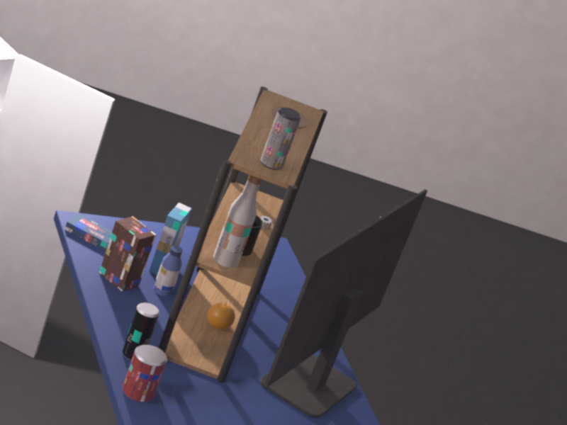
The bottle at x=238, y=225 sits 3.88 m from the camera.
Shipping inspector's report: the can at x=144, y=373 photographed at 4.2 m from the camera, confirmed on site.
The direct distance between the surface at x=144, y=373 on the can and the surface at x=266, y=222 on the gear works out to 0.57 m.
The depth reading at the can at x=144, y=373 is 4.2 m.
